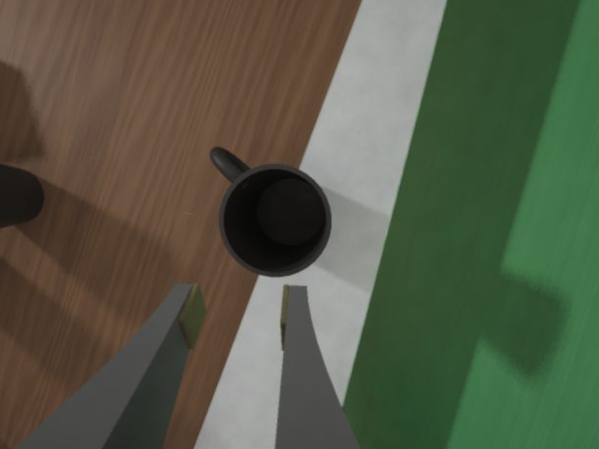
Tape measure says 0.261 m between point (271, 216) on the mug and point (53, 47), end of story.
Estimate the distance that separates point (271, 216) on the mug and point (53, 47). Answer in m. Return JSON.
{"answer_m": 0.261}
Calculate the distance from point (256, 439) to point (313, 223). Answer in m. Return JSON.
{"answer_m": 0.229}
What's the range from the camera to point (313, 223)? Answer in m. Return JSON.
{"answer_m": 0.283}
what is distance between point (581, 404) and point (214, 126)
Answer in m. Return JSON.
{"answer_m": 0.366}
